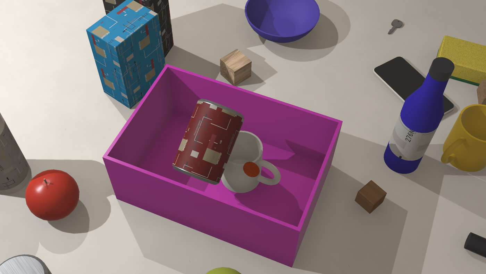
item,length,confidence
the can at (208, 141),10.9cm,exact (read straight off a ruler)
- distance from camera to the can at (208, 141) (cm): 76.8
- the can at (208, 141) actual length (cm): 10.9
